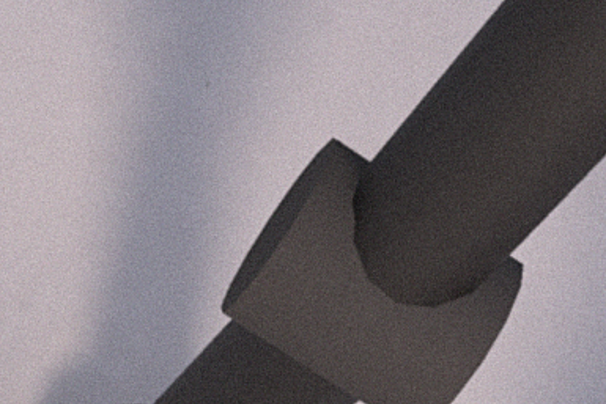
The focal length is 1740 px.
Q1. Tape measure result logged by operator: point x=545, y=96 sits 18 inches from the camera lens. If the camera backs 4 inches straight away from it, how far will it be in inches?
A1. Going by the figure you gave, it's 22 inches.

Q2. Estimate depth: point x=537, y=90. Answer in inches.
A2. The depth is 18 inches.

